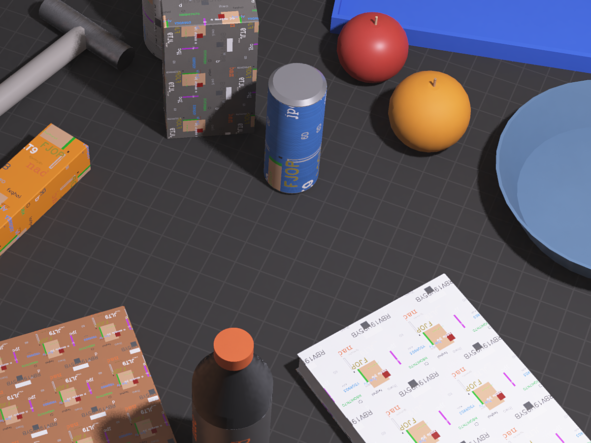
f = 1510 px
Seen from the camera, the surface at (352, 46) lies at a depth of 1.499 m.
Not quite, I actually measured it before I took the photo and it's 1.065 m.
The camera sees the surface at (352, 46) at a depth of 1.065 m.
